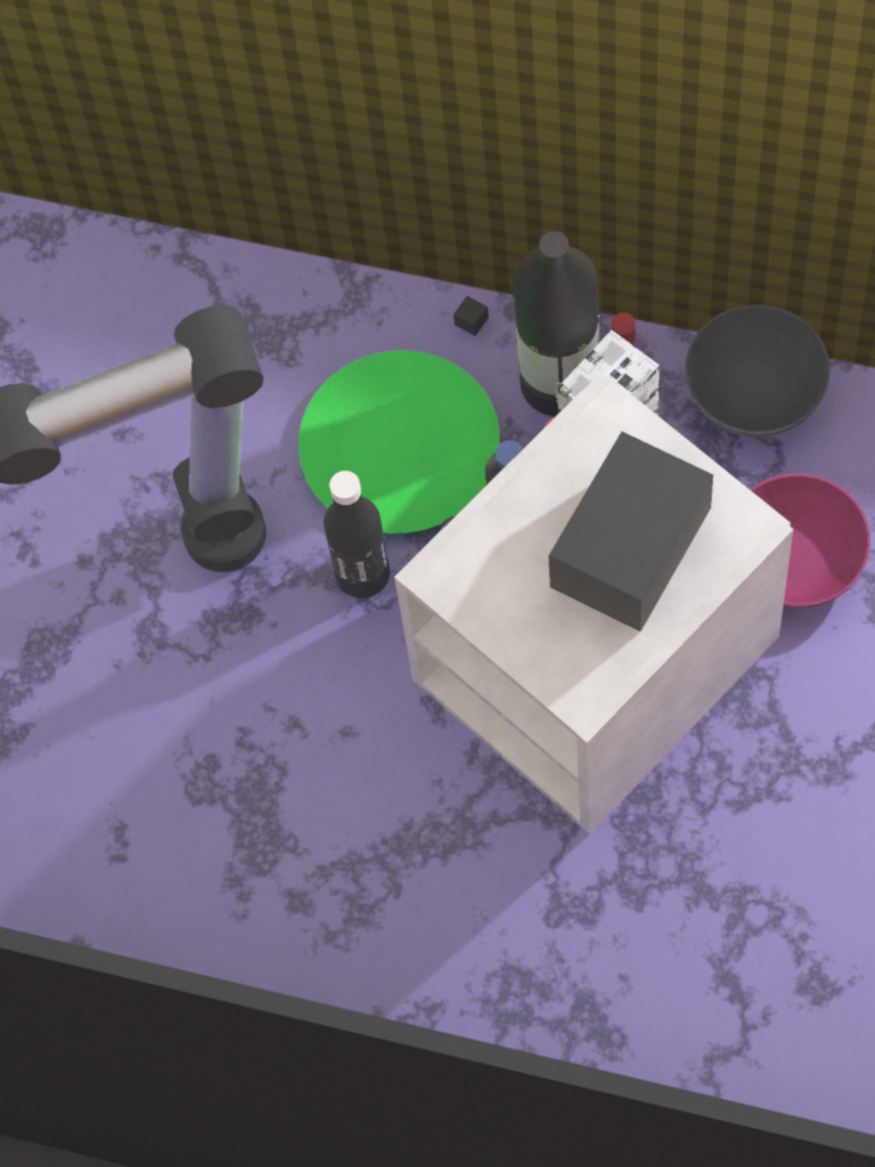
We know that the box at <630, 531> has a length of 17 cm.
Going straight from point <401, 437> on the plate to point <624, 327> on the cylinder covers 28 cm.
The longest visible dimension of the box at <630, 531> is 17 cm.
